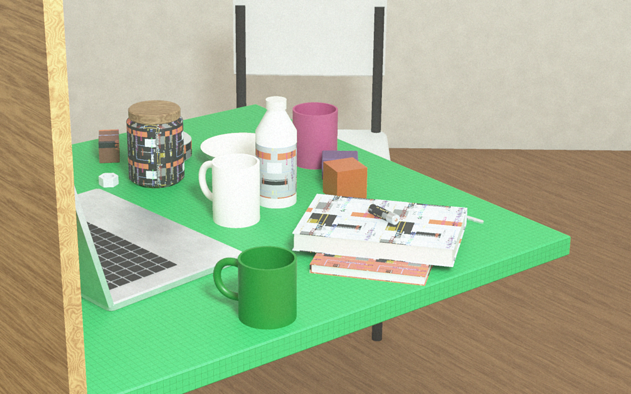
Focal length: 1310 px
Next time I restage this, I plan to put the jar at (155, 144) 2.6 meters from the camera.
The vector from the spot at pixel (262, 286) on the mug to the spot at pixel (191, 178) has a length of 0.5 meters.
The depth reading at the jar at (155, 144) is 1.9 meters.
